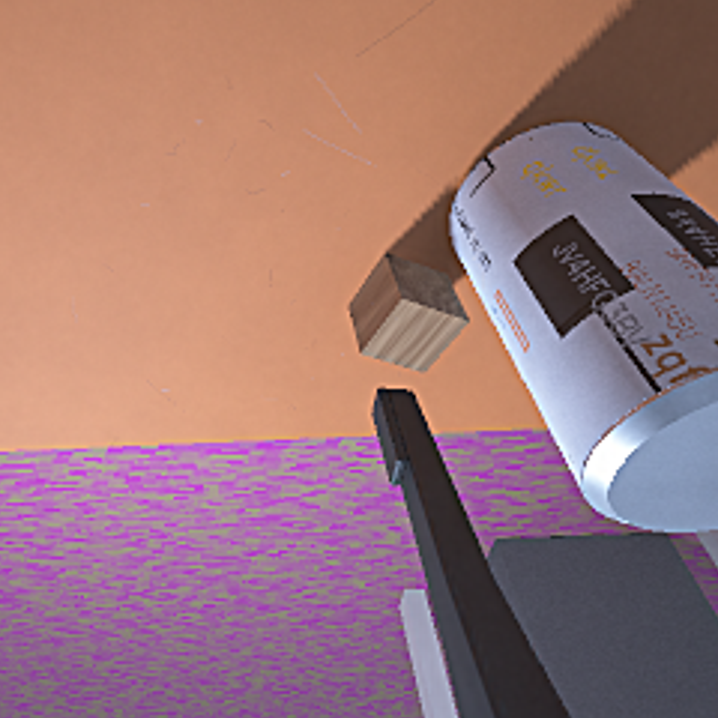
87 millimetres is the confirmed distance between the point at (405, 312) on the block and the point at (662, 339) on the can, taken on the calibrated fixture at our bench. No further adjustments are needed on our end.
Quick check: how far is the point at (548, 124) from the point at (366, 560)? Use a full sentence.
The point at (548, 124) and the point at (366, 560) are 1871 millimetres apart.
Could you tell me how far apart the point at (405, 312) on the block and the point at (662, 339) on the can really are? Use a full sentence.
From the point at (405, 312) on the block to the point at (662, 339) on the can it is 87 millimetres.
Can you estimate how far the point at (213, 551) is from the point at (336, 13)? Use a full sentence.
Measured in 3D, the distance from the point at (336, 13) to the point at (213, 551) is 1810 millimetres.
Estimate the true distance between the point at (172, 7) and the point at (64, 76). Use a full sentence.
The vector from the point at (172, 7) to the point at (64, 76) has a length of 37 millimetres.
